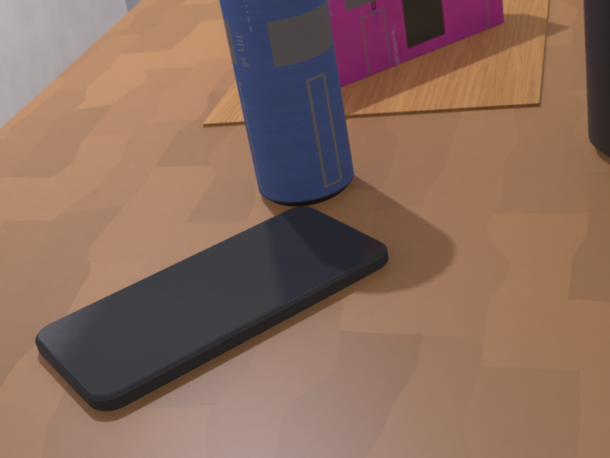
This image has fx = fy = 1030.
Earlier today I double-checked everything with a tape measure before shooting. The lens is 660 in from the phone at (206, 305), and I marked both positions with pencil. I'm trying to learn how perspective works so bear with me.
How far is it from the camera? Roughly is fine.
It looks closer to 18 in, so I'd double-check that 660 in.
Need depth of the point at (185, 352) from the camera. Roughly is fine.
17 in
